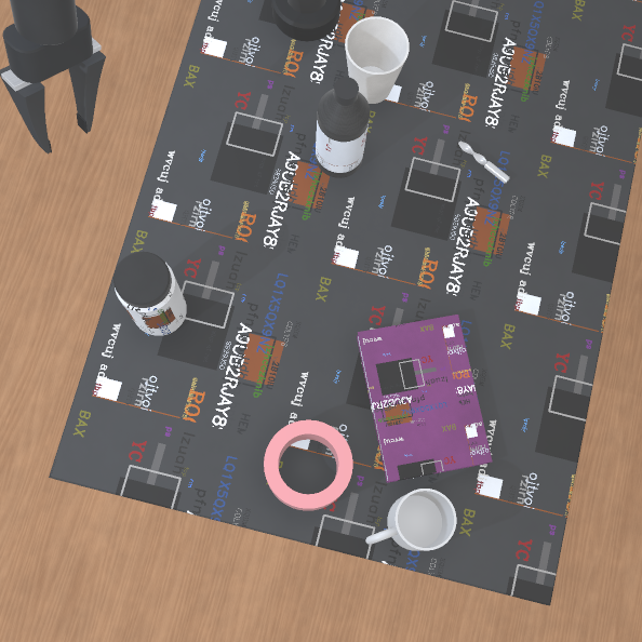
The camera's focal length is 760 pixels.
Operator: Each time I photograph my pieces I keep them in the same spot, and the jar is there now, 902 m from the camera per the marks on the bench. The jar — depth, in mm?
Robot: It looks closer to 902 millimeters, so I'd double-check that 902 m.
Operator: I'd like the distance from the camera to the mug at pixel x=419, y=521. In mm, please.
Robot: 992 millimeters
